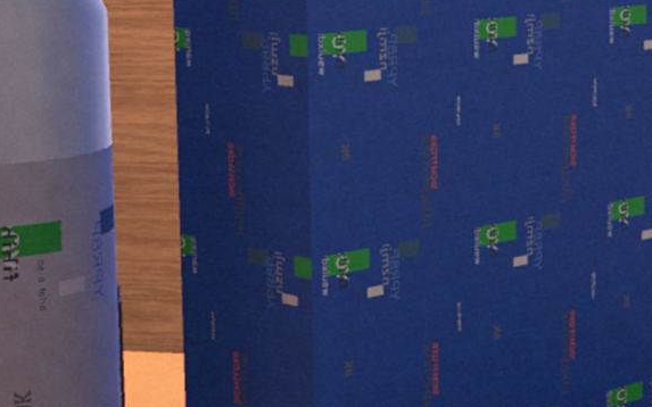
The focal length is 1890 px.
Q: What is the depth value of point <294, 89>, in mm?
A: approximately 468mm
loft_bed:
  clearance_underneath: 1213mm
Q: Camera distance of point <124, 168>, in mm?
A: approximately 2299mm
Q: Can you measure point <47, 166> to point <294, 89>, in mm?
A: approximately 69mm
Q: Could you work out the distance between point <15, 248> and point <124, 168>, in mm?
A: approximately 1822mm
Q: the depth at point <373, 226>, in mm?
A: approximately 485mm
